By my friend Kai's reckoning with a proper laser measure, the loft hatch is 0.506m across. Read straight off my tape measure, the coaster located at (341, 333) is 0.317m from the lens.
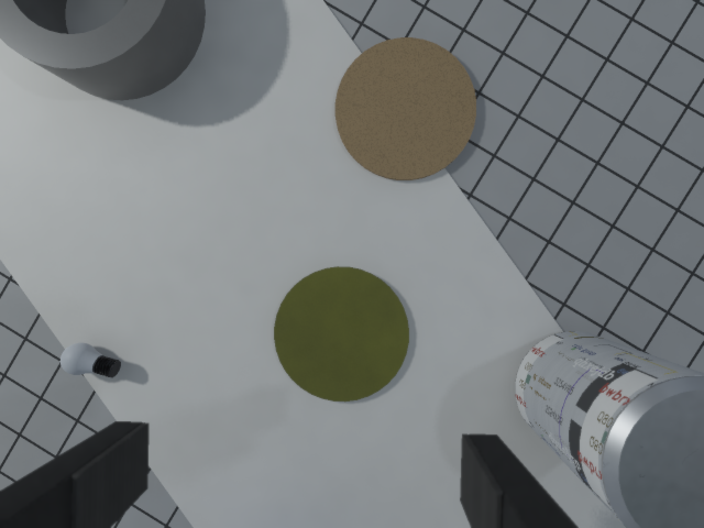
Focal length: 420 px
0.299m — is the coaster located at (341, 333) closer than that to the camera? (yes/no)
no
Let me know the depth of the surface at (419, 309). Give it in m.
around 0.319m
